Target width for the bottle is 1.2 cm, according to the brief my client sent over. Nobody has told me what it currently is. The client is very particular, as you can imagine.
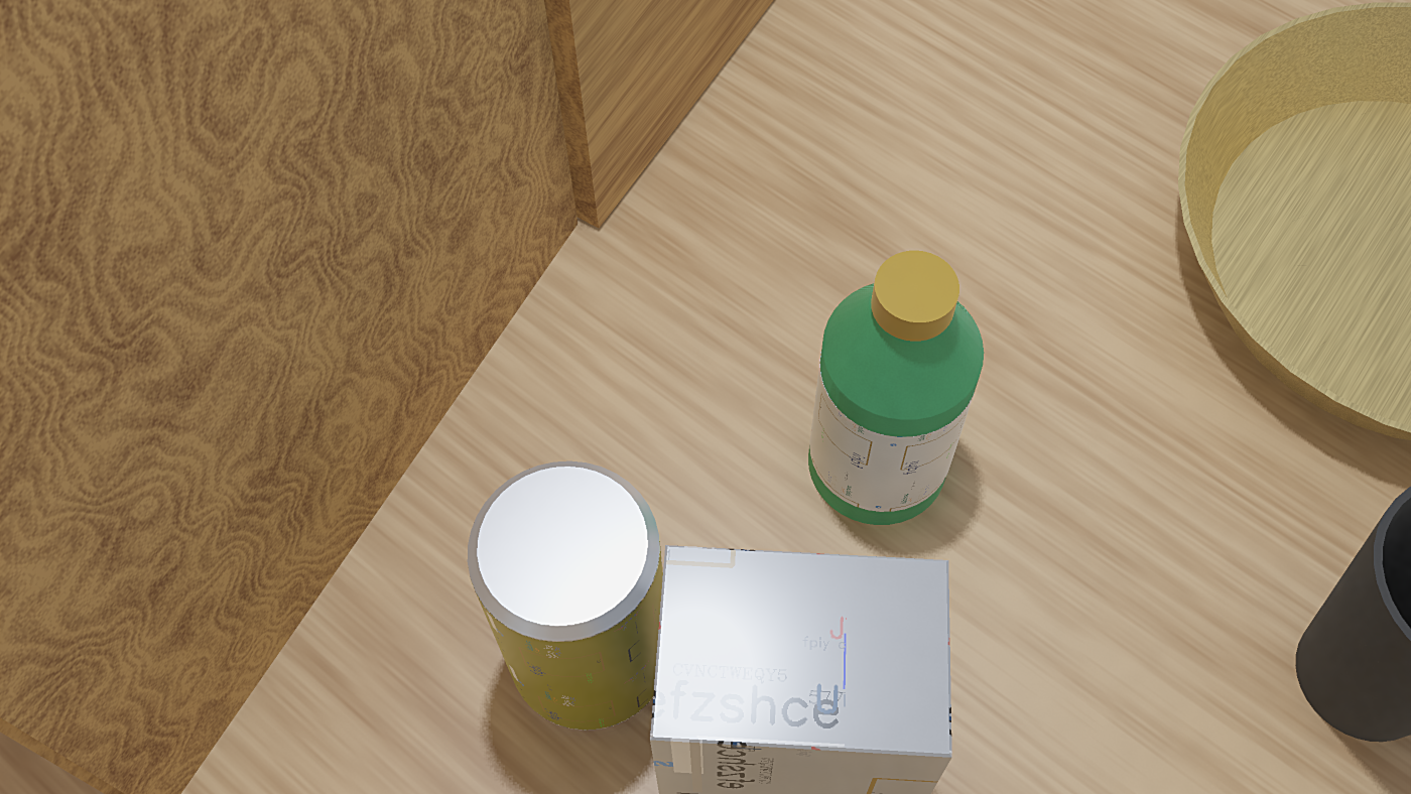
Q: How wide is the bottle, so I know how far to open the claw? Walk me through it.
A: Distance: about 55.1 cm
Endpoints: (820, 363), (968, 410)
Size in the image = sqrt((968 - 820)^2 + (410 - 363)^2) = 155 px
Focal length: about 1460 px
Physical size = distance * size in the image / focal length = 55.1 * 155 / 1460 = 5.8 cm
